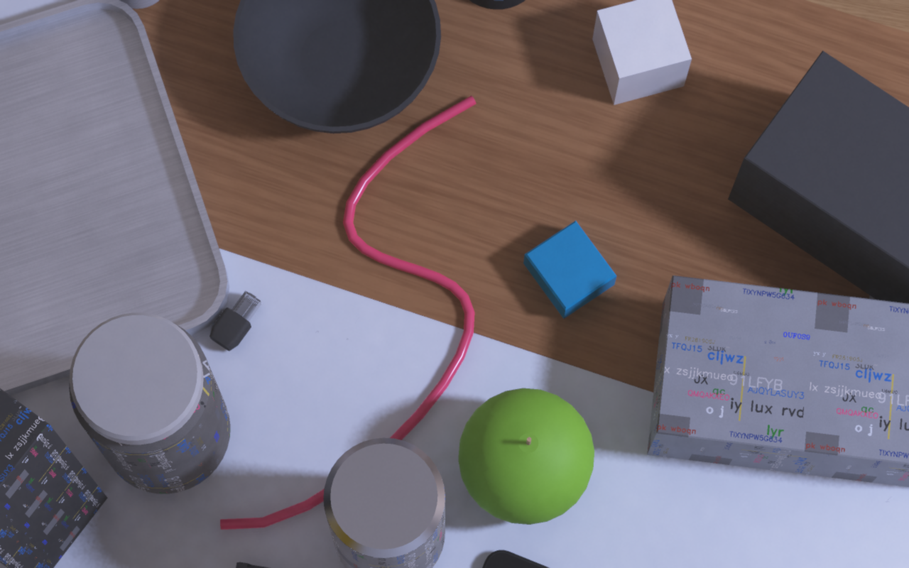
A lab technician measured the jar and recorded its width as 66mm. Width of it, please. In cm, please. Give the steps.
True size ≈ 6.6 cm (given)
There's nothing to calculate: the width is 6.6 cm.
